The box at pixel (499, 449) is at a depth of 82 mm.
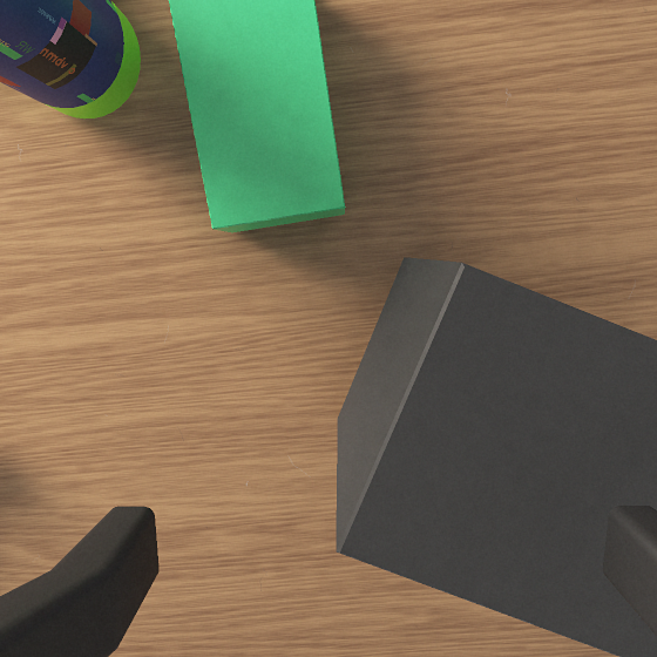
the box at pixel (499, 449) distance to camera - 82 mm
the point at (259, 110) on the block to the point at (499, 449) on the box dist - 98 mm
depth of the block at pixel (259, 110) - 119 mm
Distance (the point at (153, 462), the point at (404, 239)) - 113 mm
